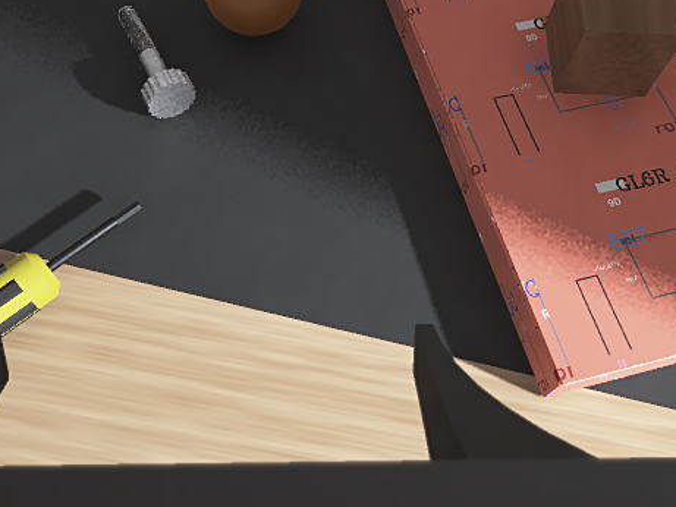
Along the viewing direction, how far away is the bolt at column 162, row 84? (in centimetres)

25 centimeters.

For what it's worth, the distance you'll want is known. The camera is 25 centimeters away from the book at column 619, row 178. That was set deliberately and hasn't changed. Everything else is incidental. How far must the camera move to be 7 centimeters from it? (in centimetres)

Going by the figure you gave, it's 18 centimeters.

